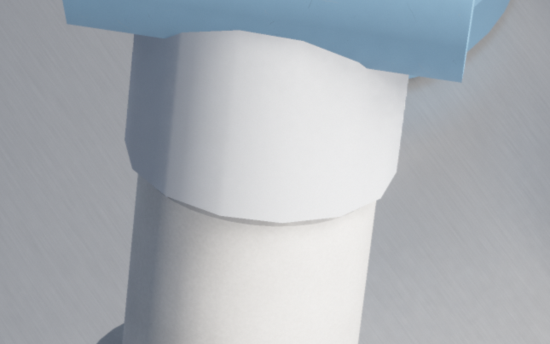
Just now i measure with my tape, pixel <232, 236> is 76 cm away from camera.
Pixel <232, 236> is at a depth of 76 cm.
